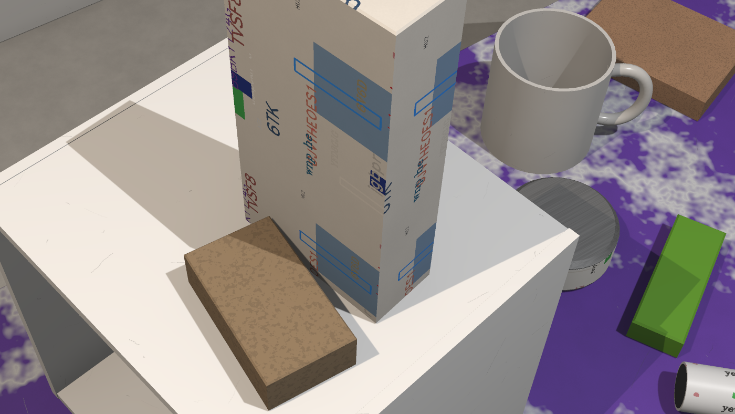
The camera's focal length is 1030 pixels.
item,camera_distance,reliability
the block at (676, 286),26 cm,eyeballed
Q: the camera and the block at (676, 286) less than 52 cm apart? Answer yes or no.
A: no
